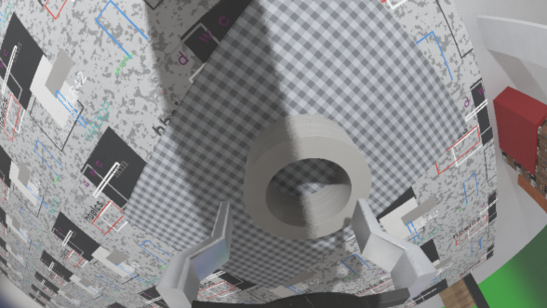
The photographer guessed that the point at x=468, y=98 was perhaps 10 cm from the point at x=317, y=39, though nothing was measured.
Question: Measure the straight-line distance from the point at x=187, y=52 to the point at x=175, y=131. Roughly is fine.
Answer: 8 cm.

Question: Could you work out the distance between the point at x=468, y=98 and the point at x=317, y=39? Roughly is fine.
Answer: 19 cm.

